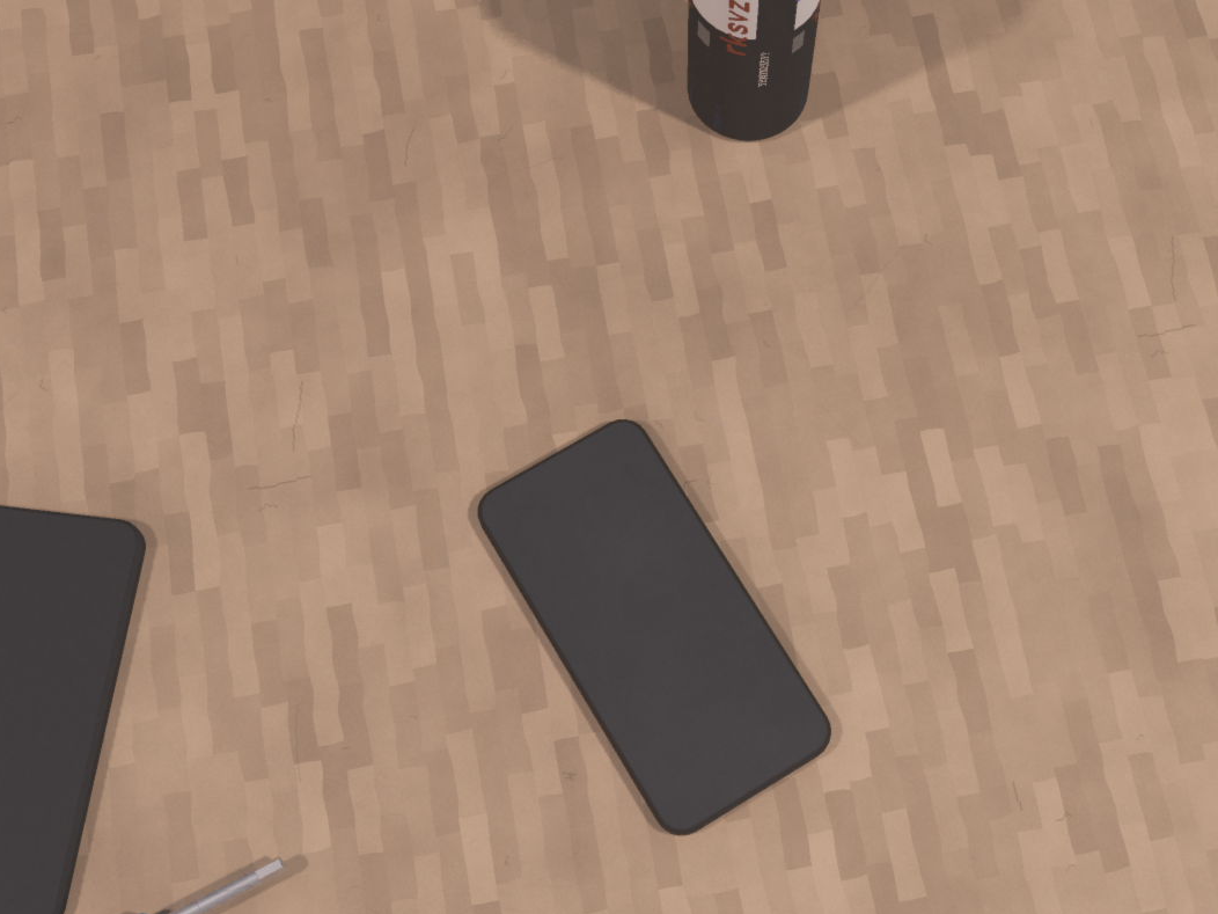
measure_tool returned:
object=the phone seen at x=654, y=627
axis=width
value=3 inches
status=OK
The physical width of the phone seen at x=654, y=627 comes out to 3 inches.
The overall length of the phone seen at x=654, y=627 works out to 6 inches.
